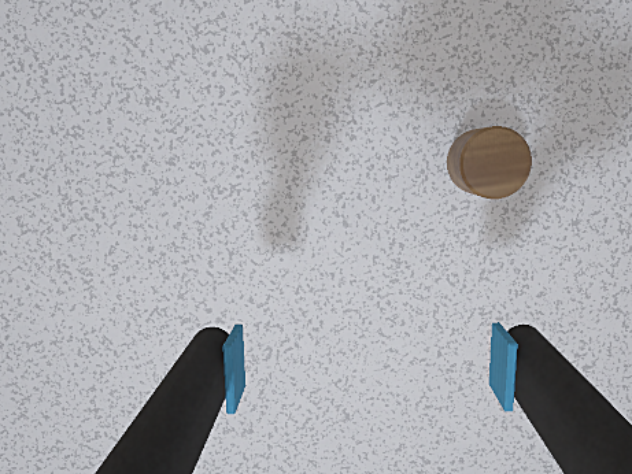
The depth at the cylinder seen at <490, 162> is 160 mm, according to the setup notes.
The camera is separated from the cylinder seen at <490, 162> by 160 mm.
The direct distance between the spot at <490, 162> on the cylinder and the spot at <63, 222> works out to 161 mm.
